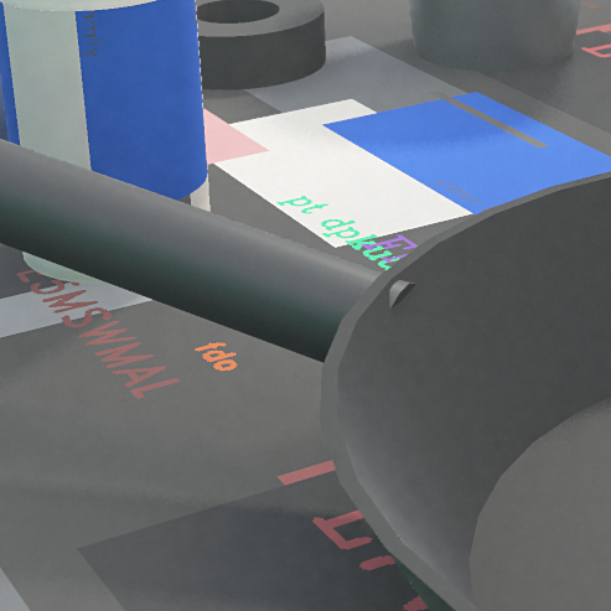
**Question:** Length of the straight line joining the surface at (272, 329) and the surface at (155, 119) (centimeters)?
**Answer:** 11.3 centimetres

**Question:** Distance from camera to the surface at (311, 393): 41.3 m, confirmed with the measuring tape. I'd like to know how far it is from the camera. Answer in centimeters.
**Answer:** It looks closer to 41.3 centimetres, so I'd double-check that 41.3 m.

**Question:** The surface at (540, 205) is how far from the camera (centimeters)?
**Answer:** 39.7 centimetres

